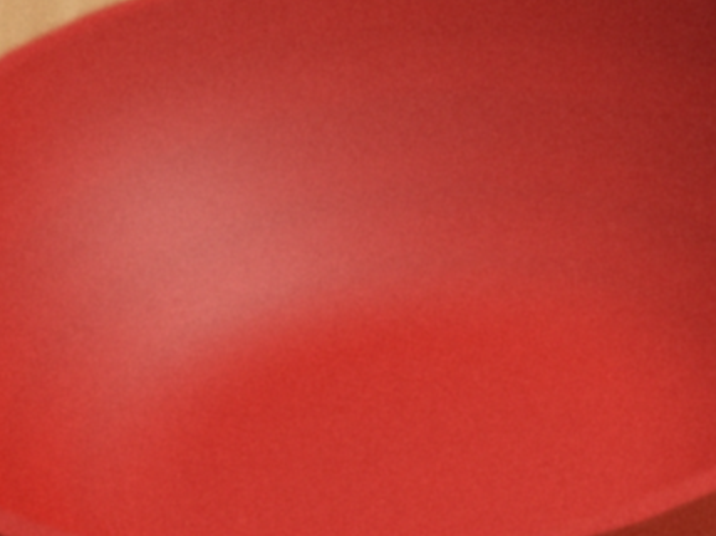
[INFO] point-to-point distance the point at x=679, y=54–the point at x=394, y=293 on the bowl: 4 cm
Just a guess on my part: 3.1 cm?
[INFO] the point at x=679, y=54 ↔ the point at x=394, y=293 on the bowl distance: 4 cm
